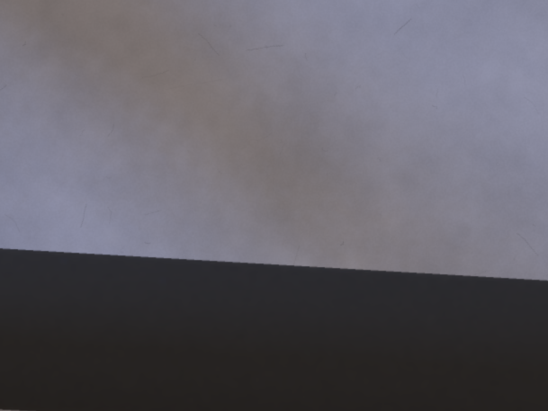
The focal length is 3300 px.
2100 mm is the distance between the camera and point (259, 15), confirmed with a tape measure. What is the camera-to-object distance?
The depth is 2100 mm.
